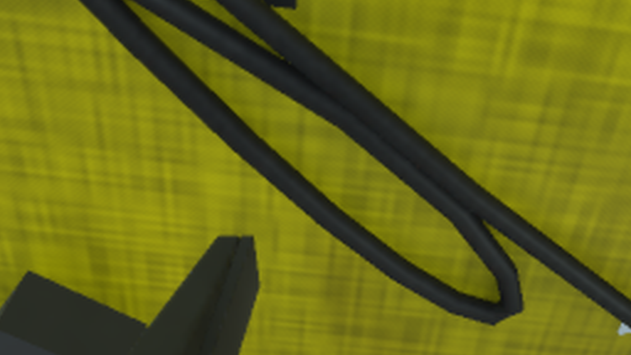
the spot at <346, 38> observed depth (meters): 0.132
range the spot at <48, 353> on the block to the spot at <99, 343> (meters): 0.011
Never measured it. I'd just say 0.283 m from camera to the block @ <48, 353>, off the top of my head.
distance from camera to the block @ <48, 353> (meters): 0.176
